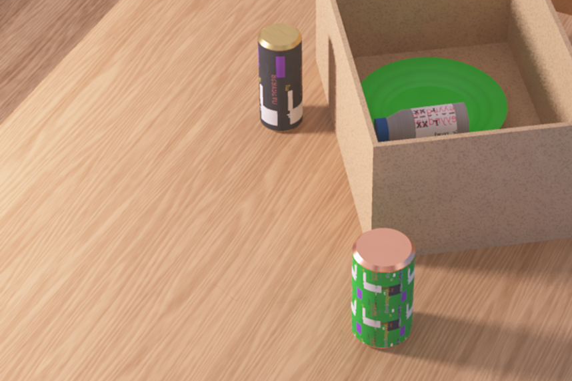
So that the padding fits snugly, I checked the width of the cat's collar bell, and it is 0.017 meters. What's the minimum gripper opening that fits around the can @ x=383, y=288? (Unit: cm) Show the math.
Distance ≈ 186.0 cm
Edges: (352, 287), (413, 288)
Size in pixels = √((413 − 352)² + (288 − 287)²) = 61 px
Focal length ≈ 1770 px
Actual size = distance × size in pixels ÷ focal length = 186.0 × 61 ÷ 1770 = 6.4 cm
